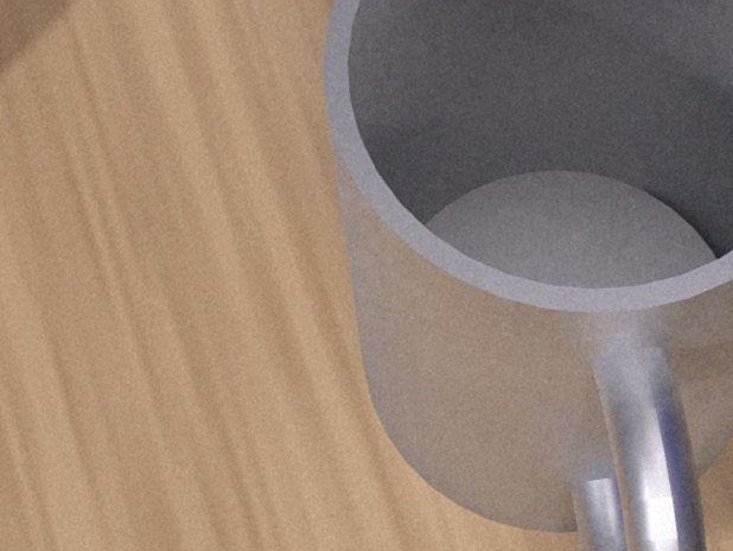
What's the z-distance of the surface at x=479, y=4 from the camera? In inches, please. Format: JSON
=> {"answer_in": 11.4}
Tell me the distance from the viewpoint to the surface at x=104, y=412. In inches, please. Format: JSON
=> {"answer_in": 13.4}
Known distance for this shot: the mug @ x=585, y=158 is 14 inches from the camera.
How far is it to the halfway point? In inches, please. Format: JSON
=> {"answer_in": 7}
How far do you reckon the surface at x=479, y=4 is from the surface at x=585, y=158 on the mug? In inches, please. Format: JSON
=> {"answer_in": 2.4}
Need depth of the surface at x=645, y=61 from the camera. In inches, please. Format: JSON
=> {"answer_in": 12.5}
